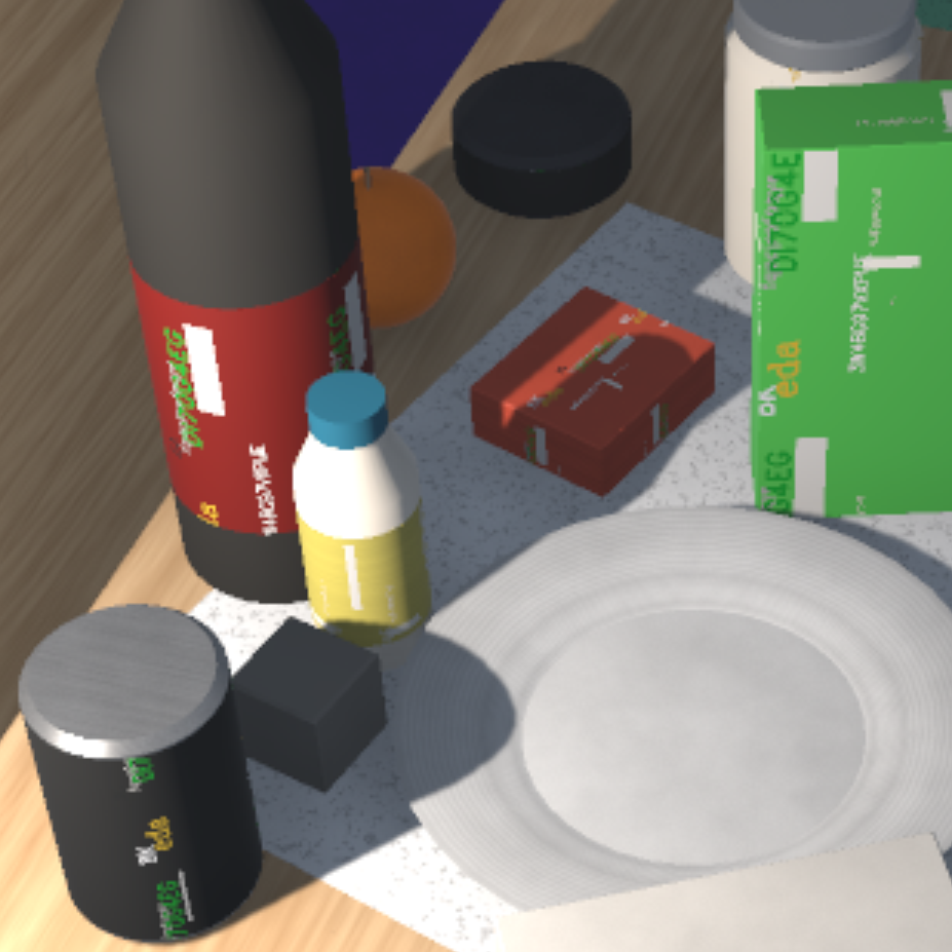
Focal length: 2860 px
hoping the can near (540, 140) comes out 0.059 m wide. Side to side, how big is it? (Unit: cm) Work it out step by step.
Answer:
Distance from the camera ≈ 133.0 cm
Edges: (454, 140), (630, 140)
Size in pixels = 630 - 454 = 176 px
Real size = distance from the camera × size in pixels / focal length = 133.0 × 176 / 2860 = 8.2 cm
